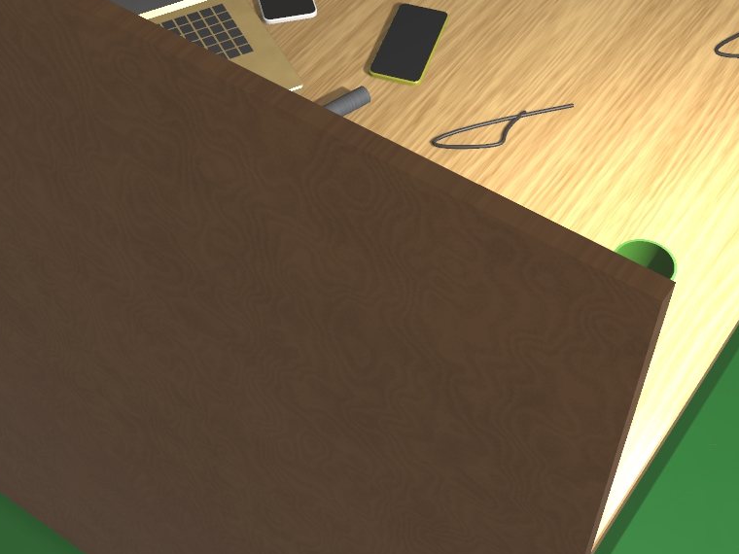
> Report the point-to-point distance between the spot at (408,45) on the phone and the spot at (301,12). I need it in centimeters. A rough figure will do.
17 cm.
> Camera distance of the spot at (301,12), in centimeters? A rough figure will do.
176 cm.
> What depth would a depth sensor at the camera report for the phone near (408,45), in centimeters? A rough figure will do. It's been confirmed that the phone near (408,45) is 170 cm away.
170 cm.
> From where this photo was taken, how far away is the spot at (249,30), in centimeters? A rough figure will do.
171 cm.
